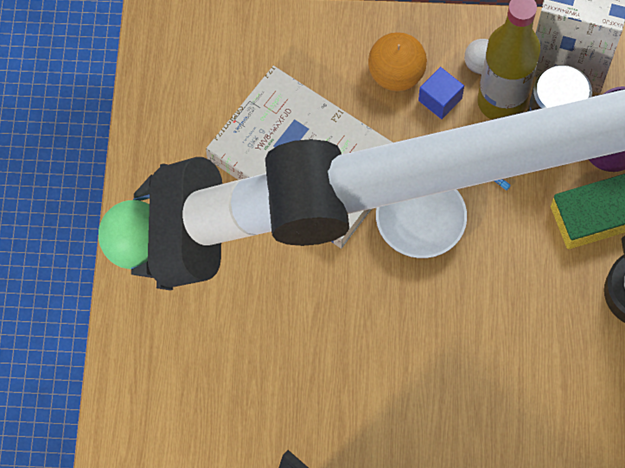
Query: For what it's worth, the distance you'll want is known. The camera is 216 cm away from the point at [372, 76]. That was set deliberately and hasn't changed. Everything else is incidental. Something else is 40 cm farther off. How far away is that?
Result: 256 cm
